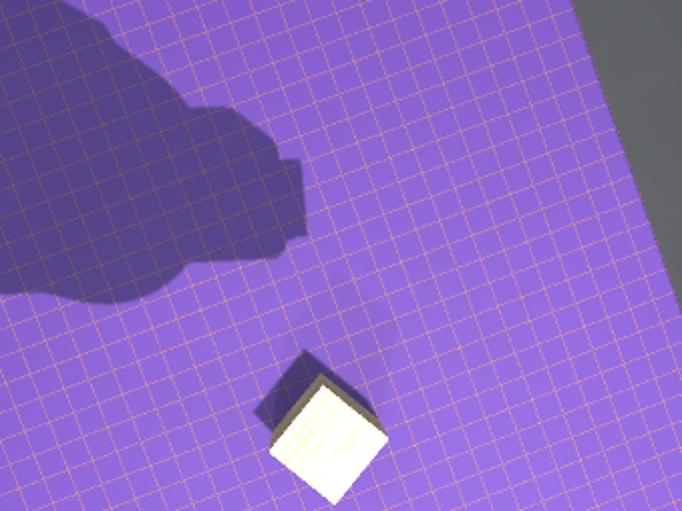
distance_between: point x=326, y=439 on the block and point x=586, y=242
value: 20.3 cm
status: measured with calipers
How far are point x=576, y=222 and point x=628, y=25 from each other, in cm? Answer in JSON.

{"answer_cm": 94.3}

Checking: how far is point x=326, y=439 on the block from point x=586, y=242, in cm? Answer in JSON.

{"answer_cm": 20.3}

